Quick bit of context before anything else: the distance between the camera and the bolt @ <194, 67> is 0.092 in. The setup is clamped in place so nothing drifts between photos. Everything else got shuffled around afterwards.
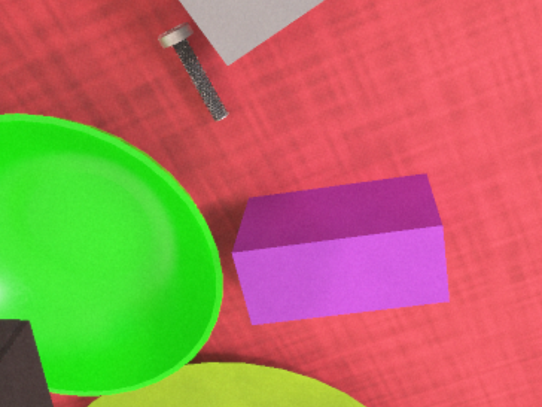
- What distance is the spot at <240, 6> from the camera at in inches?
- about 8.8 in
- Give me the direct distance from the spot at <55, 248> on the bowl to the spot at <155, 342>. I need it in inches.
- about 2.9 in
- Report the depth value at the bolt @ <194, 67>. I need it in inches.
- Roughly 10.4 in. The 0.092 in figure must have the wrong number or unit.
